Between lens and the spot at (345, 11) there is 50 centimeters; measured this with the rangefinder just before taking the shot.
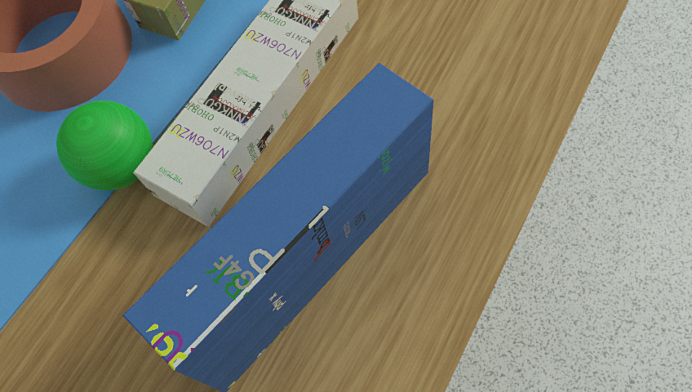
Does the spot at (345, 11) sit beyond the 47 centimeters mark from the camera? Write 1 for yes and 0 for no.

1

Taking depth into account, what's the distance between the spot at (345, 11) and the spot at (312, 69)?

5.5 centimeters

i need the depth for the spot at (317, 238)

36.4 centimeters

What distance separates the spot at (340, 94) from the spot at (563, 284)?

79.2 centimeters

